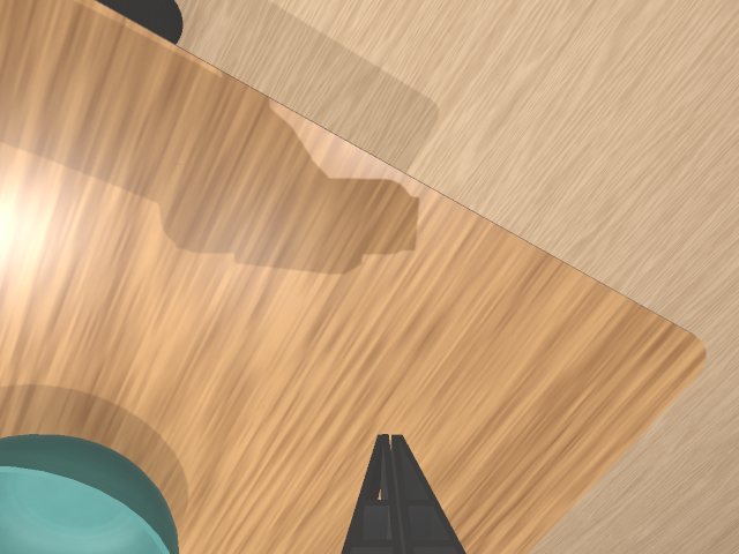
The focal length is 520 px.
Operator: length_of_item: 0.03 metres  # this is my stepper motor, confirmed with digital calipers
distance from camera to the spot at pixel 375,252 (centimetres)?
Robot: 21.9 cm
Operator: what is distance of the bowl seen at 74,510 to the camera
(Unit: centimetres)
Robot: 26.5 cm
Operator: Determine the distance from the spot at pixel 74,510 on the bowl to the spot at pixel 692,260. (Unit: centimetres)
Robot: 107.3 cm
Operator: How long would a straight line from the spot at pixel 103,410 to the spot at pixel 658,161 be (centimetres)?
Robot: 95.6 cm
